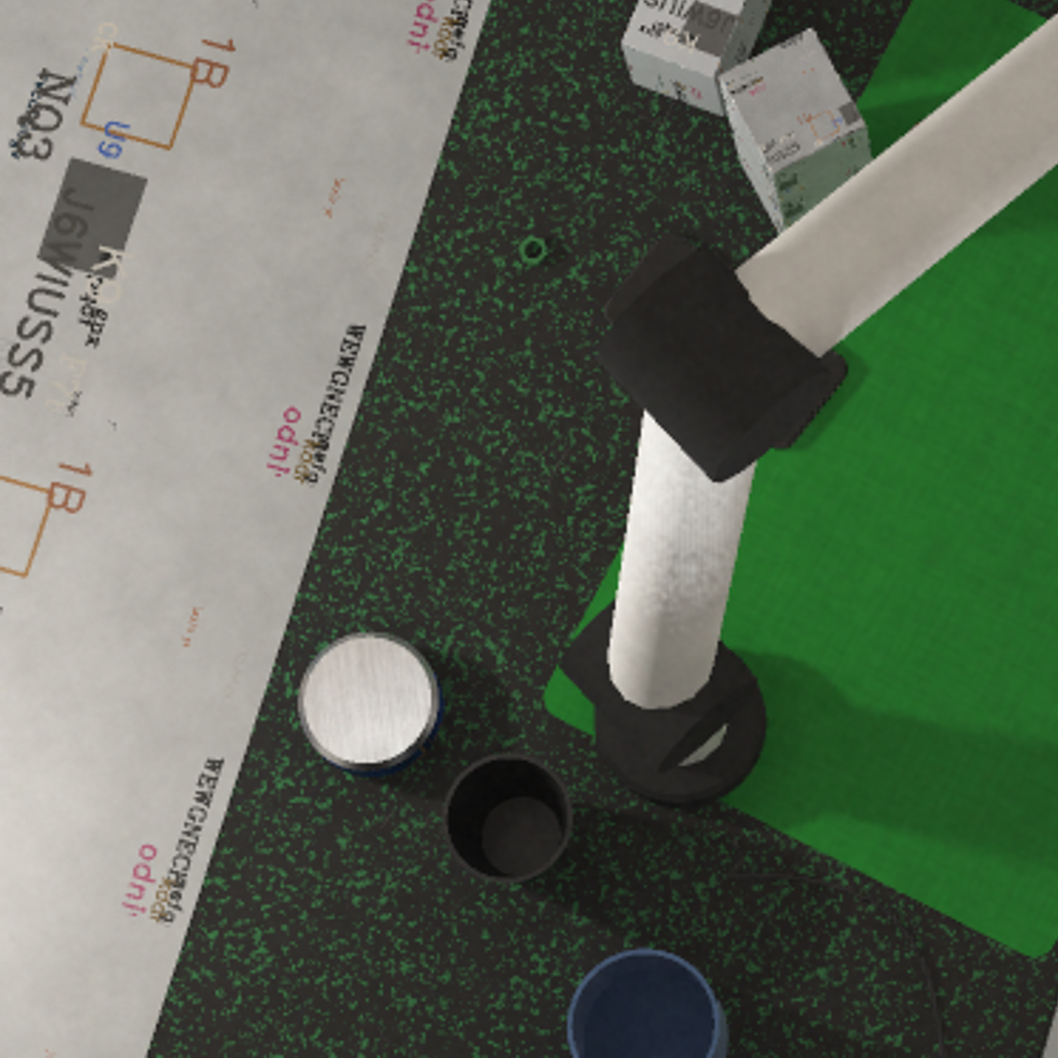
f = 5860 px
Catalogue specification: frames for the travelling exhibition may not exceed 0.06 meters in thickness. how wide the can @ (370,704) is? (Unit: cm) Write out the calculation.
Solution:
Distance: about 353.9 cm
Edge pixels: (299, 704), (441, 704)
Apparent span = 441 - 299 = 142 px
Physical span = distance * apparent span / focal length = 353.9 * 142 / 5860 = 8.6 cm
